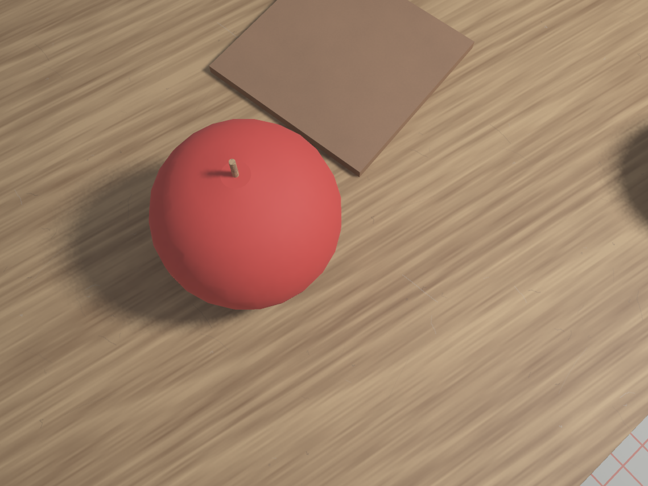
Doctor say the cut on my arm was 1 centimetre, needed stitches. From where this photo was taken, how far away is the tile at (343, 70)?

35.6 centimetres

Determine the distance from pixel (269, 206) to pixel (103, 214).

11.7 centimetres

